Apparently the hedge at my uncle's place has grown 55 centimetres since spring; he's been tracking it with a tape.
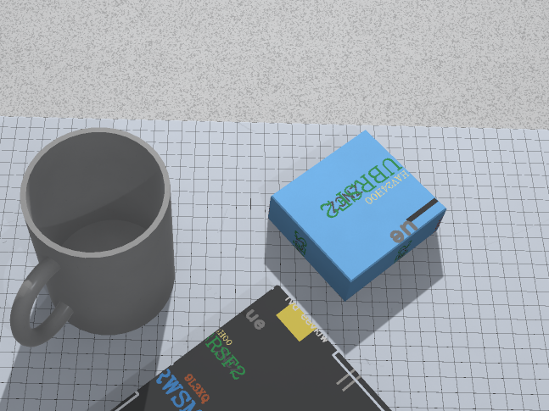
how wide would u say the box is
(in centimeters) About 8.3 centimetres.
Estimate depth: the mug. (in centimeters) About 60.3 centimetres.
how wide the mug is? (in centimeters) About 7.7 centimetres.
